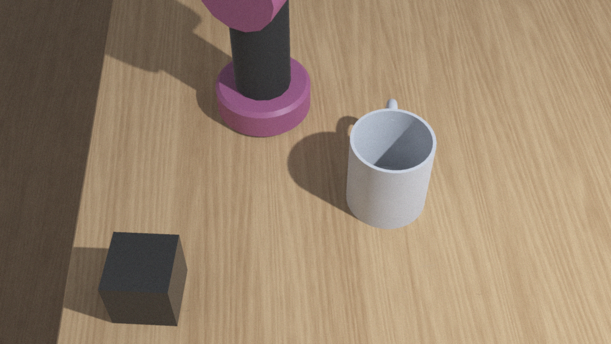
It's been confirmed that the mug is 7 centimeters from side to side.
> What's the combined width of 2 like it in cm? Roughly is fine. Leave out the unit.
14
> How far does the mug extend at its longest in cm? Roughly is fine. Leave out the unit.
11
